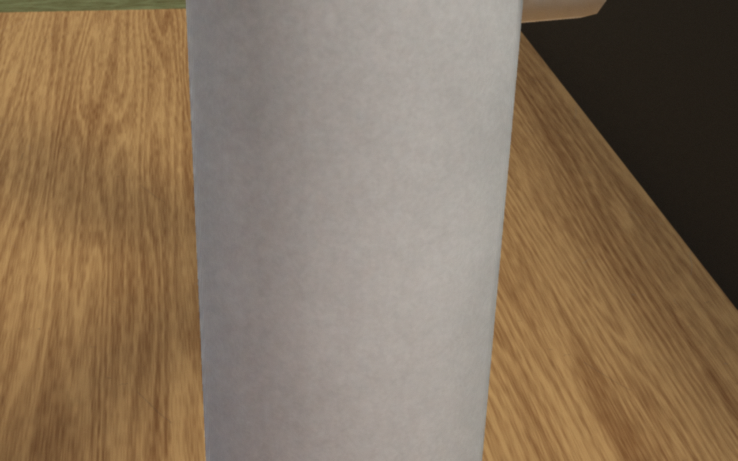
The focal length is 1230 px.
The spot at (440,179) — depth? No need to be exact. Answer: roughly 17 cm
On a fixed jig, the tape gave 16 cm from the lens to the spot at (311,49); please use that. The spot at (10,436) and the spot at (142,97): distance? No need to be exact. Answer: roughly 44 cm
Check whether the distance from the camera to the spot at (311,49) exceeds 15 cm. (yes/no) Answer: yes
